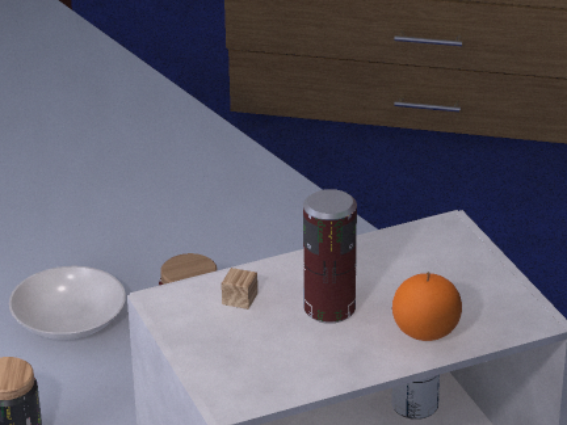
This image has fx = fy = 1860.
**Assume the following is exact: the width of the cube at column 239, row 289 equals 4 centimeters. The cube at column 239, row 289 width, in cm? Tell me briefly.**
4 centimeters, going by the figure you gave.

